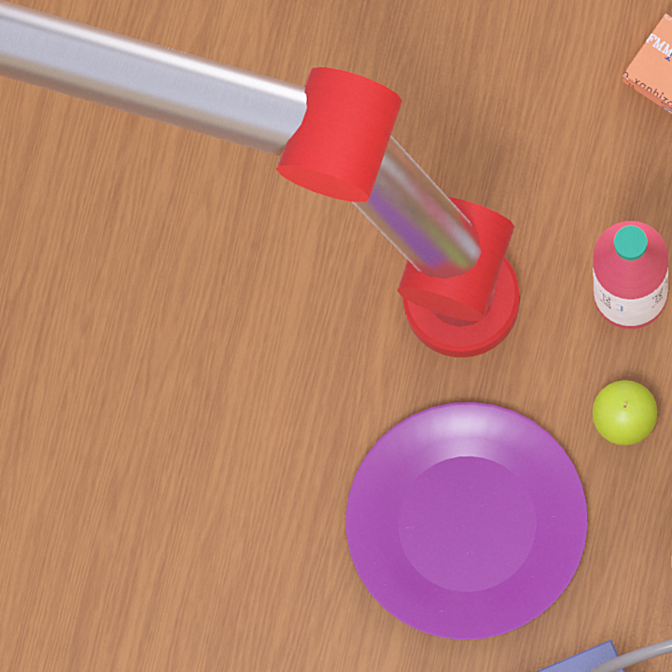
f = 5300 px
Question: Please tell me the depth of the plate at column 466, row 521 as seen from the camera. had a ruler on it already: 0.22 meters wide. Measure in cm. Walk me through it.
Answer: Real size ~ 22.0 cm (from the question)
Opposite edges: (346, 520), (586, 520)
Size in the image = 586 - 346 = 240 px
Depth = focal length * real size / size in the image = 5300 * 22.0 / 240 = 485.8 cm
